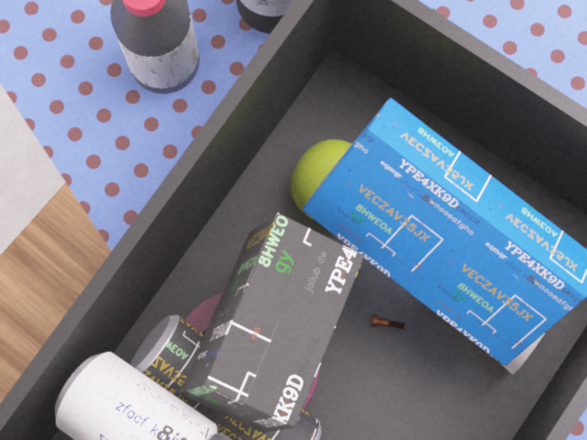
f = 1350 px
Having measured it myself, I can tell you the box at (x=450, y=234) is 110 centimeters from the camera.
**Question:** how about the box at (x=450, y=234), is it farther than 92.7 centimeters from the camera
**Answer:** Yes.

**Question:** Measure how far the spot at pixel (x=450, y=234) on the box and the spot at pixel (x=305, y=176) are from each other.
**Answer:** 18.6 centimeters.

